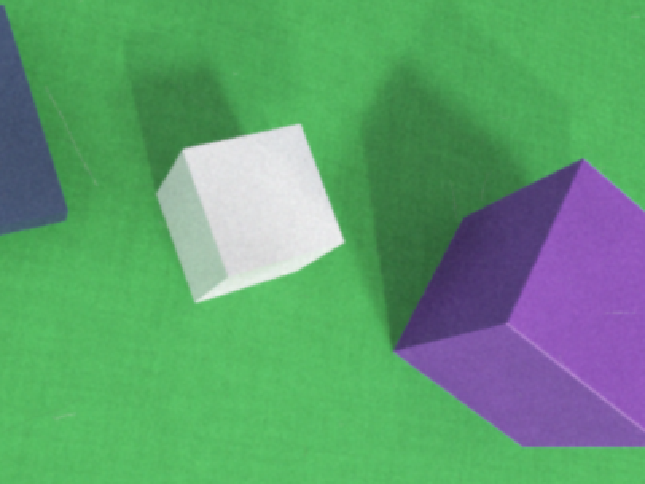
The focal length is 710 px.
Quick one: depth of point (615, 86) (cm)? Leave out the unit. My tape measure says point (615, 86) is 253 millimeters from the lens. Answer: 25.3
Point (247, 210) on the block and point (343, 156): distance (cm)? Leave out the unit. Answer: 5.5
